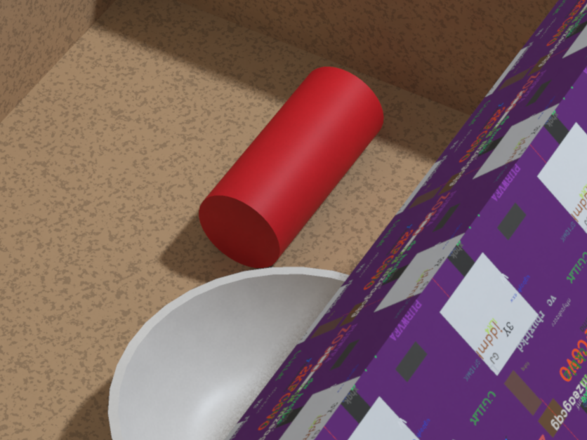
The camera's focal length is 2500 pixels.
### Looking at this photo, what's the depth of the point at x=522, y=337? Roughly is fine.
The depth is 24 inches.

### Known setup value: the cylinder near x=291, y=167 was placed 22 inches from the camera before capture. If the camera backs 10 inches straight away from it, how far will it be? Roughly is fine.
Going by the figure you gave, it's 32 inches.

